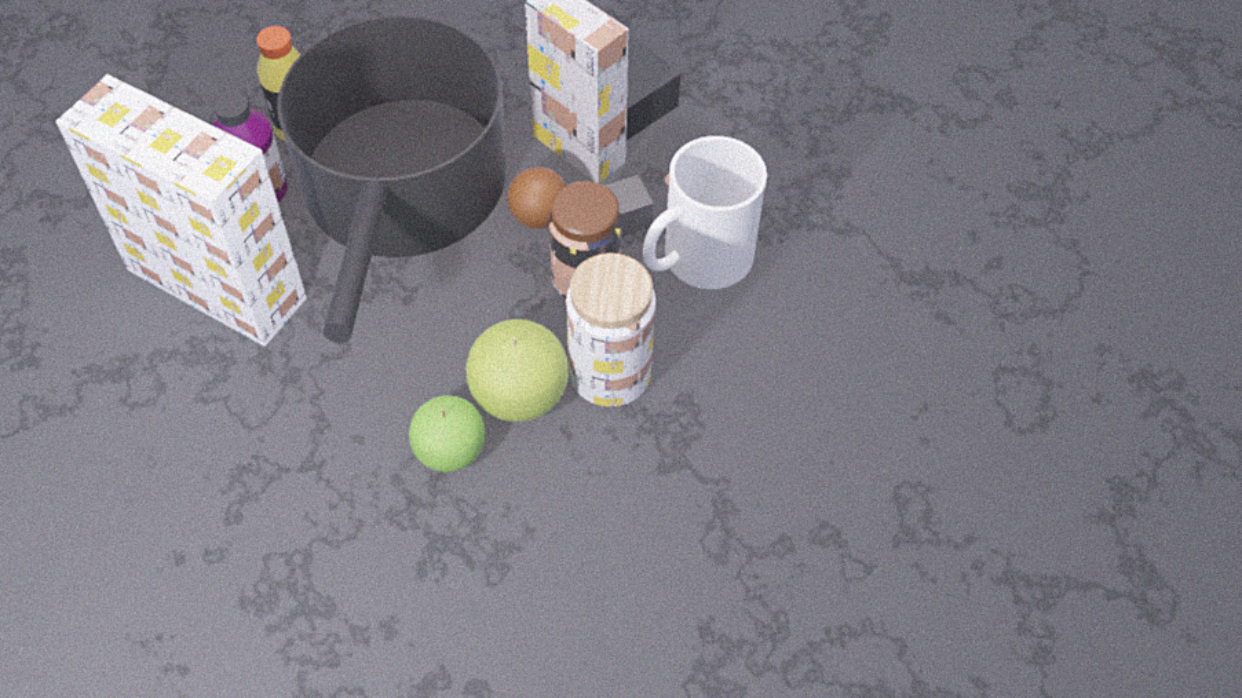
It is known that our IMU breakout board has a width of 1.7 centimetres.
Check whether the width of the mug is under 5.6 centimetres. no
